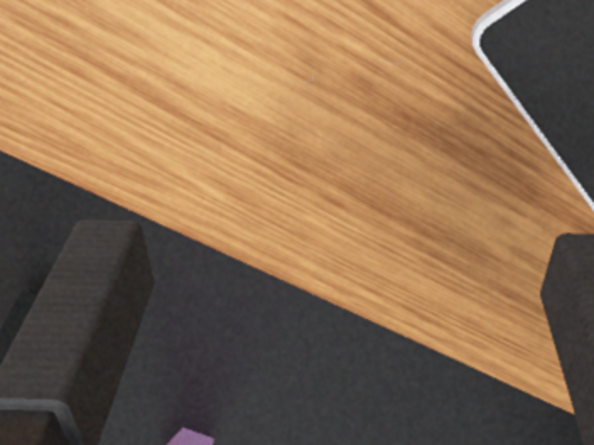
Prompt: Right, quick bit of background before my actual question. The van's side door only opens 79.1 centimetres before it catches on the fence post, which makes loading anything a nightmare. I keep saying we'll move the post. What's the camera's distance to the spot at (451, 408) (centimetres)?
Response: 194.9 centimetres.

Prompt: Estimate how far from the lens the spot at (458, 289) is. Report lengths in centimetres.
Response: 33.9 centimetres.

